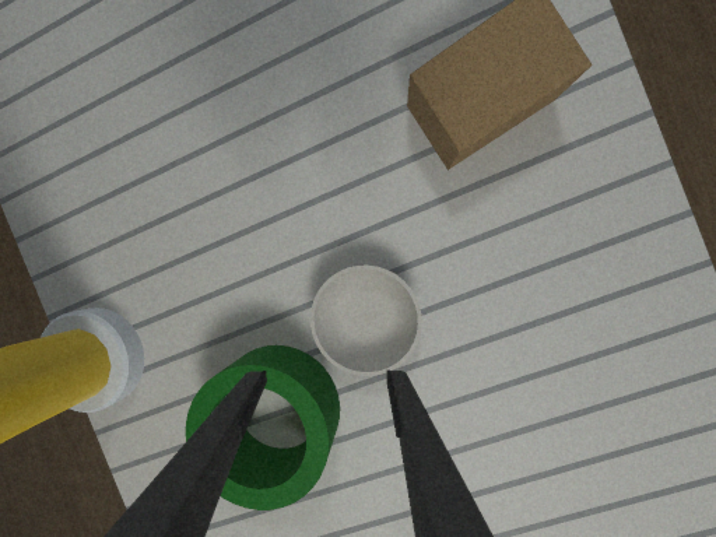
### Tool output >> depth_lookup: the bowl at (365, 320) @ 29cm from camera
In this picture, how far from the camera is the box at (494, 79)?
22.1cm

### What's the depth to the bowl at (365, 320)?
29cm

